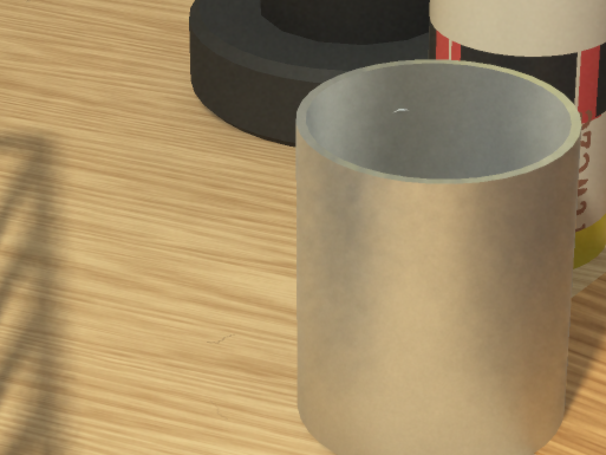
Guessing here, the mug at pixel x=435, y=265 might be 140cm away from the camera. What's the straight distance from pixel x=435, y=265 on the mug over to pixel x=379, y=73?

~8cm

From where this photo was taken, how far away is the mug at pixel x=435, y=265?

~68cm

